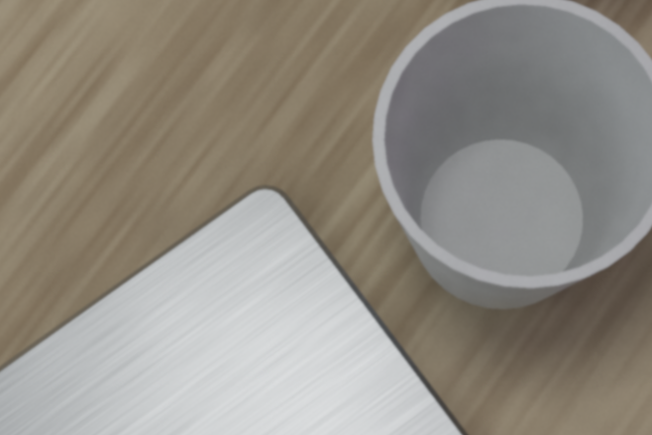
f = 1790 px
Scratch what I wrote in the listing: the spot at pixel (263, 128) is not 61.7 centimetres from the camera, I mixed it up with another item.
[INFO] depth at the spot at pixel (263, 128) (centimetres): 56.5
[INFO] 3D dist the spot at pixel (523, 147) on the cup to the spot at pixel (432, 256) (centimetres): 10.5
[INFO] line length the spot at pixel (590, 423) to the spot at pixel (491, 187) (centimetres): 7.8
